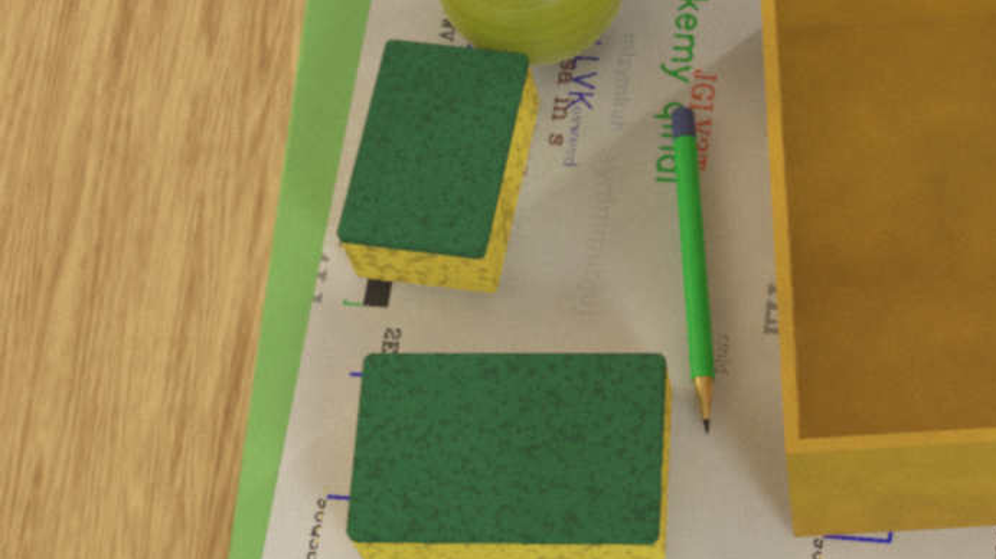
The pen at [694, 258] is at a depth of 88 centimeters.
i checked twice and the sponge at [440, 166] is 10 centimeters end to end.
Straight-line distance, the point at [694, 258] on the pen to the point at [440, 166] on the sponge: 11 centimeters.
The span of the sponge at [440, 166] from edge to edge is 7 centimeters.
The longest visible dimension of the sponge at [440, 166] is 10 centimeters.
